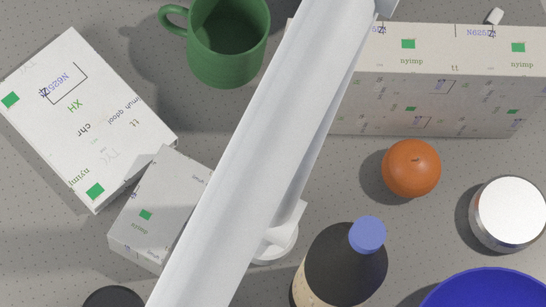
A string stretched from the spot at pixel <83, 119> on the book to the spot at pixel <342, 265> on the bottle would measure 38.3 cm.
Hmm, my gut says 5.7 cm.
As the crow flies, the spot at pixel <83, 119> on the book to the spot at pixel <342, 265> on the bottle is 38.3 cm.
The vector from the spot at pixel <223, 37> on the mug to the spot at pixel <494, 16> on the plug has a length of 32.6 cm.
